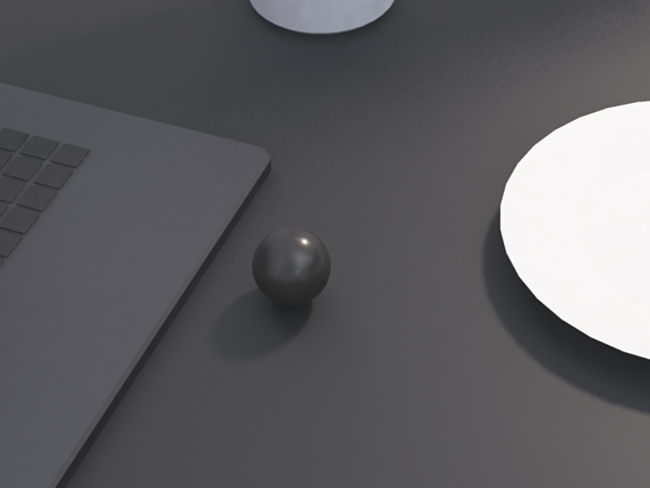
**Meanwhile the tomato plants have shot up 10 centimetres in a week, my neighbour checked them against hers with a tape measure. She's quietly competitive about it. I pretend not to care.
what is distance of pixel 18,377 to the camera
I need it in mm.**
877

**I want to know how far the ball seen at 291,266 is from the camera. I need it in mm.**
898

